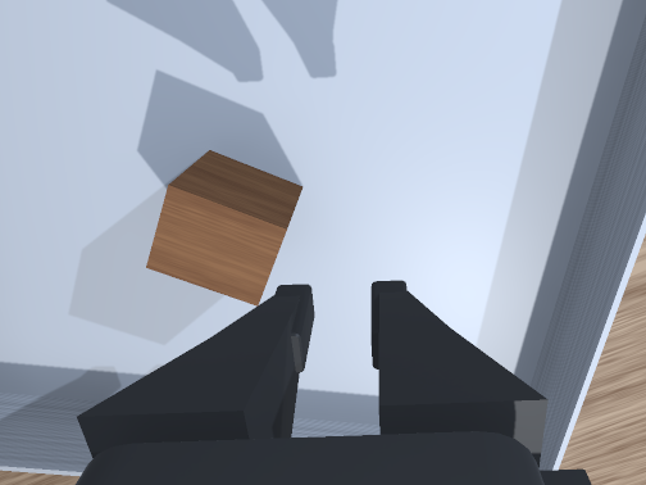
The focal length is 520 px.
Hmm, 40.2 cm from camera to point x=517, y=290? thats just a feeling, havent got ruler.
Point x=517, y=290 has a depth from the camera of 24.6 cm.
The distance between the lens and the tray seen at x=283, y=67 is 21.5 cm.
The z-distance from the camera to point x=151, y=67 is 22 cm.
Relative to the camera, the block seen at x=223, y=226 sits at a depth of 18.9 cm.
